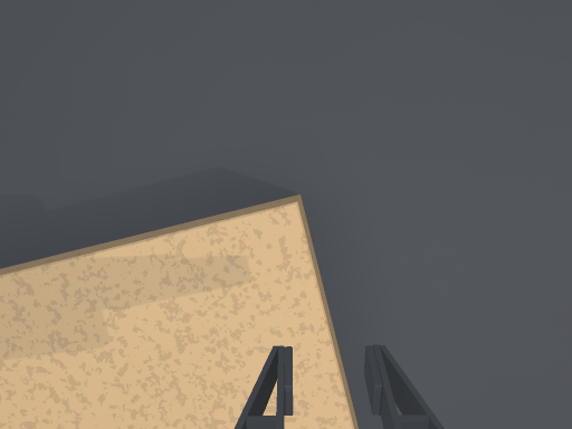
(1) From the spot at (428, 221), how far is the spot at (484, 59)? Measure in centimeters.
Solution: Close to 8.5 cm.
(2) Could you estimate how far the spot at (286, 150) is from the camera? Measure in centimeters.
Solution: The camera is 25.3 cm from the spot at (286, 150).
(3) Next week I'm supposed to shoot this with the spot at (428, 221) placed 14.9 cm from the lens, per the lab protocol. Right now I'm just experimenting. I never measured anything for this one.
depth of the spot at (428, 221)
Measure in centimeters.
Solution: The camera is 25.3 cm from the spot at (428, 221).
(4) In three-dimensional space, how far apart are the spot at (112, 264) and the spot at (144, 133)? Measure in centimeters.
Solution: About 8.1 cm.
